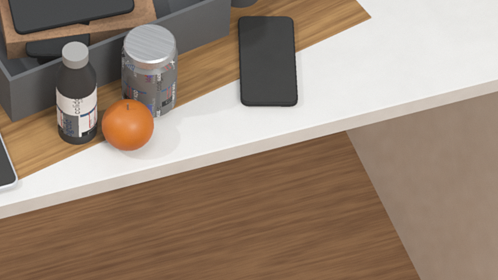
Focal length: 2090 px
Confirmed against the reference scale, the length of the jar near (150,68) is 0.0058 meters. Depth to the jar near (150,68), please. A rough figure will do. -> The jar near (150,68) sits about 2.4 meters away.
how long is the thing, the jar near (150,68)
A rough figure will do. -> It looks closer to 0.1 meters, so I'd double-check that 0.0058 meters.
